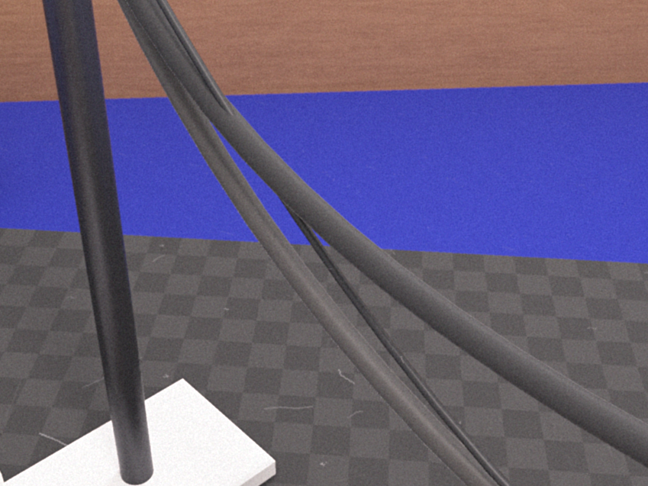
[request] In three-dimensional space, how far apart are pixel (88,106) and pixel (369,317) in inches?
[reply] About 6 in
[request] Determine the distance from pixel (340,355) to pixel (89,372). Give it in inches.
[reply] About 6 in
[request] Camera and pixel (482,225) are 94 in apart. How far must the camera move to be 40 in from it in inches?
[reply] 54 in
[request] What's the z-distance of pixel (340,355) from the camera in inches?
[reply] About 25 in
